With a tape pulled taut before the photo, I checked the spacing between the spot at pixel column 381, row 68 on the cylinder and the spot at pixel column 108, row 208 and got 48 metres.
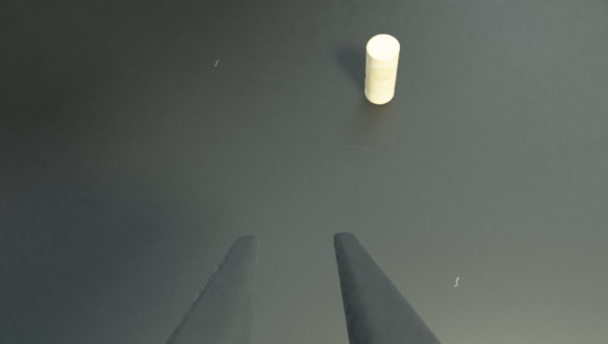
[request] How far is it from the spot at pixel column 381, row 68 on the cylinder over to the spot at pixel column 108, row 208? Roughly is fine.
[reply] 48 metres can't be right. It looks like about 0.22 metres.
